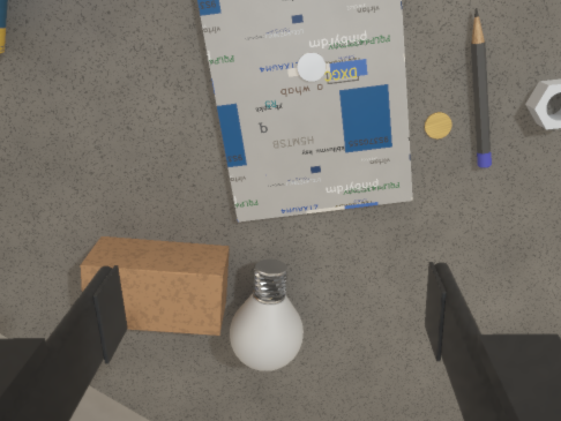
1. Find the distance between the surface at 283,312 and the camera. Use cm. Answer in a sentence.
The camera sees the surface at 283,312 at a depth of 42.5cm.
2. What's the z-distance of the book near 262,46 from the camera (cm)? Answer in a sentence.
The camera sees the book near 262,46 at a depth of 38cm.
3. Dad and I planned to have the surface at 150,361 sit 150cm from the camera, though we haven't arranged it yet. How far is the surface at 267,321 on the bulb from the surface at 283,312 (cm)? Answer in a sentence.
In the real scene, the surface at 267,321 on the bulb and the surface at 283,312 are separated by 1.4cm, point to point.
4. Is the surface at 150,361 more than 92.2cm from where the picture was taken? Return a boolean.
false
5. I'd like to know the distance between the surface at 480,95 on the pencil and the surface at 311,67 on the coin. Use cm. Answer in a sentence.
The straight-line distance between the surface at 480,95 on the pencil and the surface at 311,67 on the coin is 12.4cm.
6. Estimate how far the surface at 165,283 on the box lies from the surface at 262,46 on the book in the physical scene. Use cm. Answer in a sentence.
The vector from the surface at 262,46 on the book to the surface at 165,283 on the box has a length of 18.2cm.
